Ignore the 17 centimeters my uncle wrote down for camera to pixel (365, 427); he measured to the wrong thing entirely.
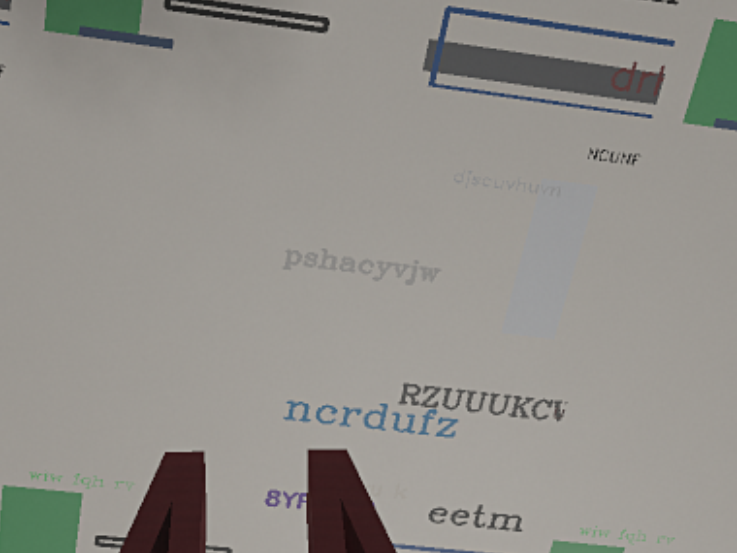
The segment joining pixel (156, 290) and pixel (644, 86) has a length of 8 centimeters.
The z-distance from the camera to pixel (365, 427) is 22 centimeters.
